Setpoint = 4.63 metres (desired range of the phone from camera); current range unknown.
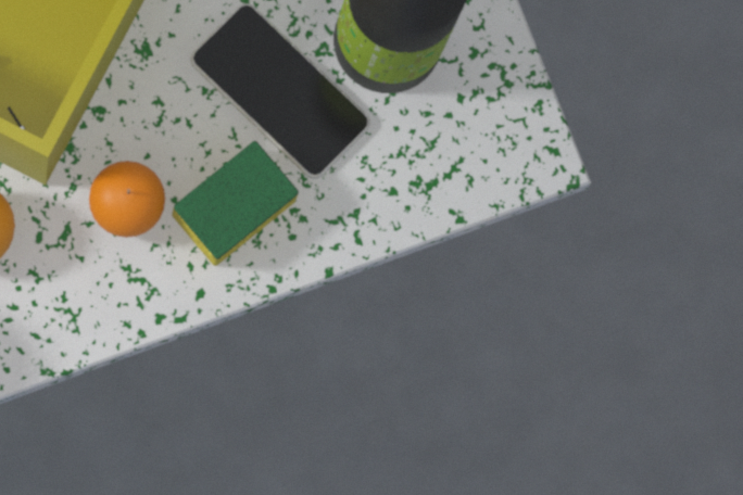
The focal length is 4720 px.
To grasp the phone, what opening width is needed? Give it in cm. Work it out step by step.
Distance from the camera: about 379.5 cm
Opposite edges: (250, 122), (309, 60)
Apparent size = sqrt((309 - 250)^2 + (122 - 60)^2) = 86 px
True size = distance from the camera * apparent size / focal length = 379.5 * 86 / 4720 = 6.9 cm
